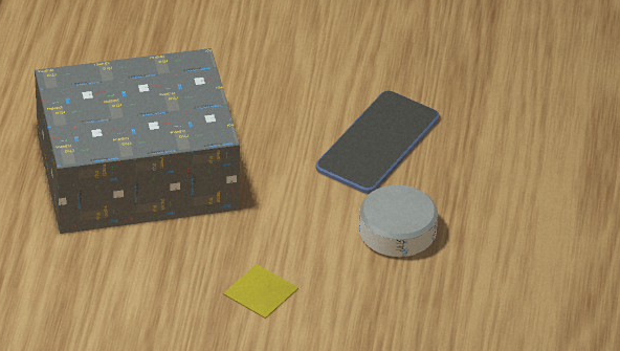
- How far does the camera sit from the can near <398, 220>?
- 3.45 m
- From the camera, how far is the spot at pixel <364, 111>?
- 3.61 m
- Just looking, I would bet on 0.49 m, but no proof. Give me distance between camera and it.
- 3.61 m
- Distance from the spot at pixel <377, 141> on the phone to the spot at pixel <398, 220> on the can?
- 0.16 m
